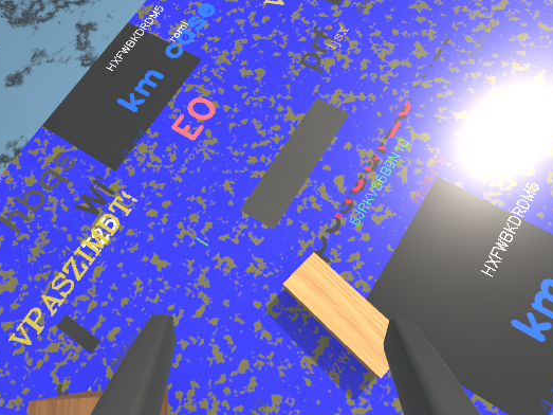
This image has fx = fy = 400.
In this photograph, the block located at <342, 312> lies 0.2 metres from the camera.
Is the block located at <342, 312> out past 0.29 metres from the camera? No.
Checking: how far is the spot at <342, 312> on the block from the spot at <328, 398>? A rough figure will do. About 0.05 metres.
